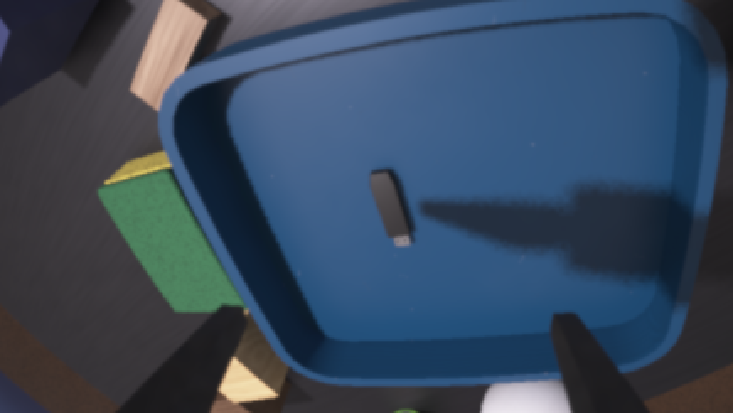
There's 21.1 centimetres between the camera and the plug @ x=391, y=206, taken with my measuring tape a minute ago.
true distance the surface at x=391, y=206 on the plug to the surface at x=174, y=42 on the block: 12.3 centimetres
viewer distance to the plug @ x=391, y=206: 21.1 centimetres
